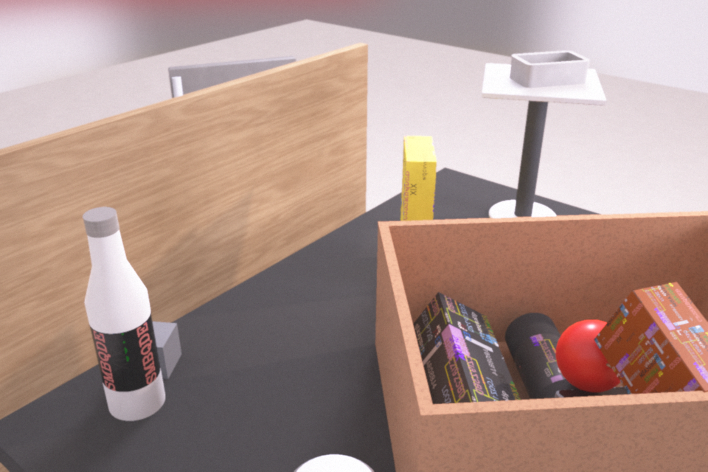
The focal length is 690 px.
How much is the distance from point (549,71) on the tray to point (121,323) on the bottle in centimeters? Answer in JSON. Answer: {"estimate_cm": 67.4}
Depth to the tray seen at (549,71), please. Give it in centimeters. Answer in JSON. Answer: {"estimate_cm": 97.9}
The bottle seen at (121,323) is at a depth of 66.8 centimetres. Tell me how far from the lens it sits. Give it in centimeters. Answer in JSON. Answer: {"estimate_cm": 66.8}
